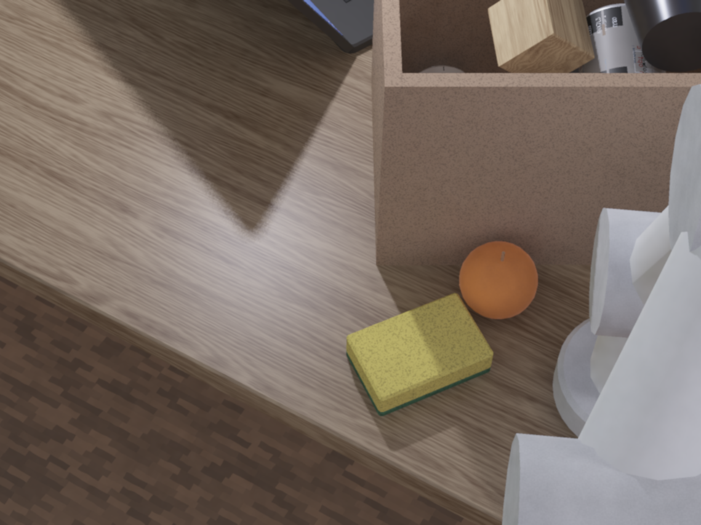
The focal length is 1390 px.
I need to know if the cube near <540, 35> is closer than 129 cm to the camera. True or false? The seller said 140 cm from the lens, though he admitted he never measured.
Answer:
true
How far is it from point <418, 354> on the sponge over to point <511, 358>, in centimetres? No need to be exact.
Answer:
8 cm
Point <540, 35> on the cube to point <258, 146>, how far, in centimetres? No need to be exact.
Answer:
28 cm
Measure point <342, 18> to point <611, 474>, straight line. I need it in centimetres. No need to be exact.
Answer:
74 cm
